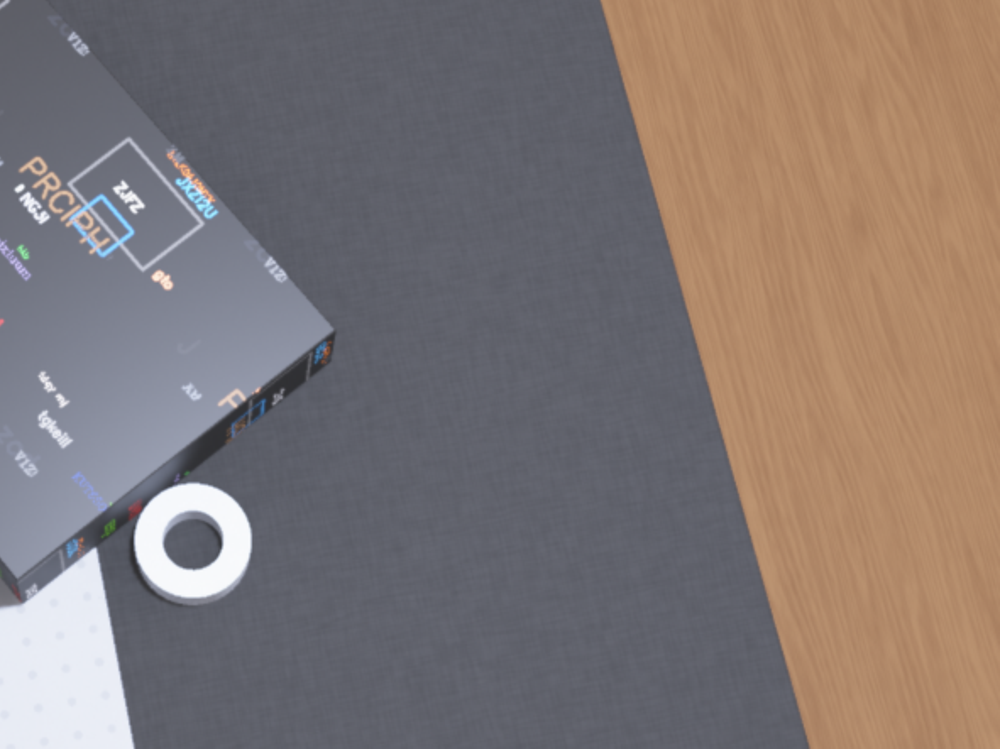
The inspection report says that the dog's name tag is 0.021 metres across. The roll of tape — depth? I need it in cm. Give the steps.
Real size ~ 5.8 cm
Edges: (136, 545), (249, 545)
Size in the image = 249 - 136 = 113 px
Focal length ~ 2890 px
Distance = focal length * real size / size in the image = 2890 * 5.8 / 113 = 148.3 cm
